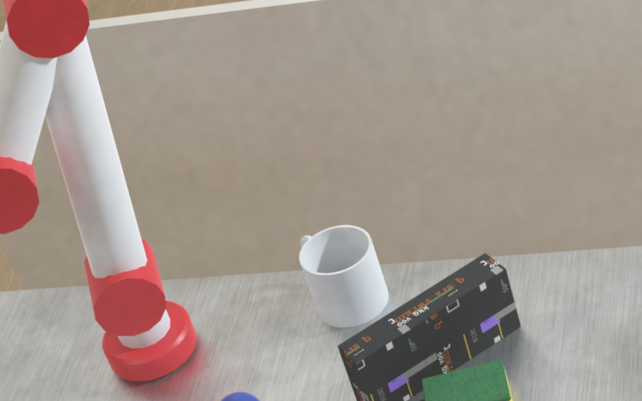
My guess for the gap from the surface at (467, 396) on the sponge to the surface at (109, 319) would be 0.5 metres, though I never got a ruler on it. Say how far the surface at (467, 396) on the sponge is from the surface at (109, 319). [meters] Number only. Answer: 0.4
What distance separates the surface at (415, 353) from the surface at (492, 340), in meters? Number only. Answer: 0.1
